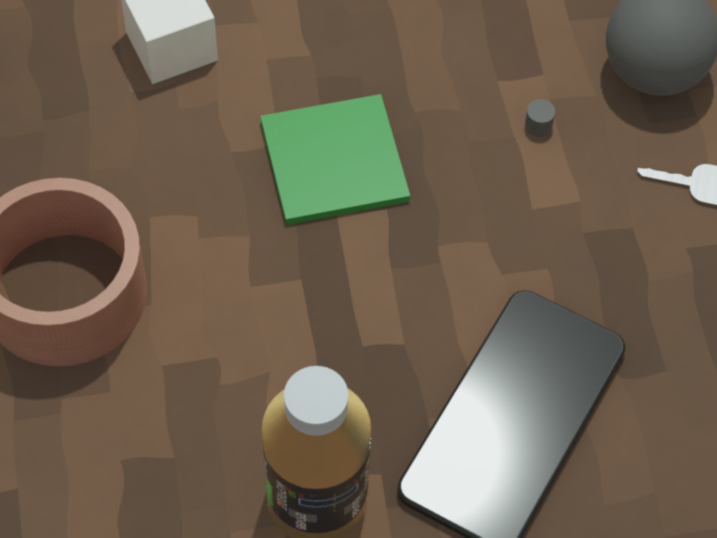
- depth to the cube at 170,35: 107 cm.
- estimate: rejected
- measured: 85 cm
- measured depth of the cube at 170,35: 85 cm.
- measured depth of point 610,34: 85 cm.
